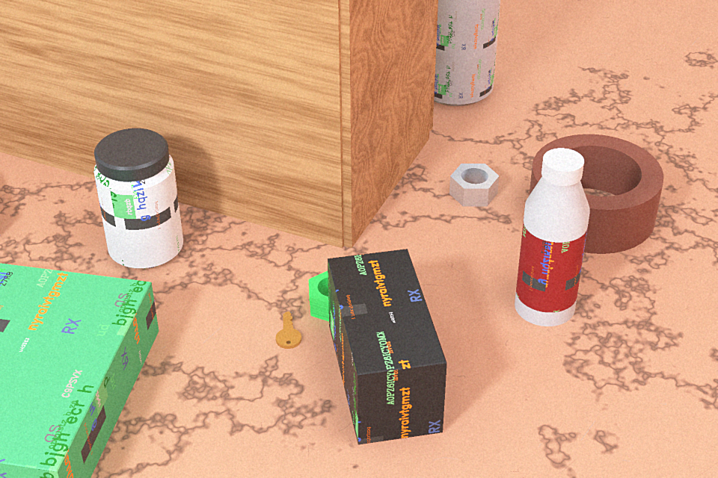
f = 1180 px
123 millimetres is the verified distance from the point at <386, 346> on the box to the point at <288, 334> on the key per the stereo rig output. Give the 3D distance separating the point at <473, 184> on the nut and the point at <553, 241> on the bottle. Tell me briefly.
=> Straight line: 167 millimetres.
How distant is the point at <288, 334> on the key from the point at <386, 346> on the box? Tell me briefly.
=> That's given as 123 millimetres.
